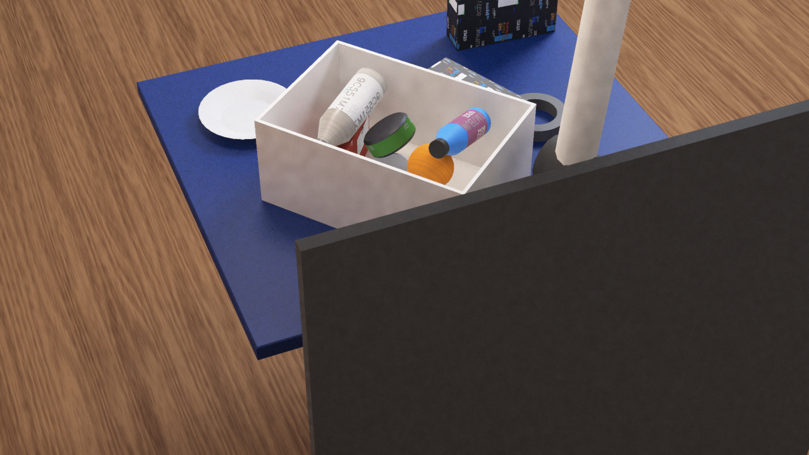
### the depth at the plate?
2.47 meters.

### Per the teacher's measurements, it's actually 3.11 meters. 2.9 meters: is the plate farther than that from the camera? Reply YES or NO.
YES.

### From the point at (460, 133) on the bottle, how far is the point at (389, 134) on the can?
0.15 meters.

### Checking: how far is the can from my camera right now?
2.74 meters.

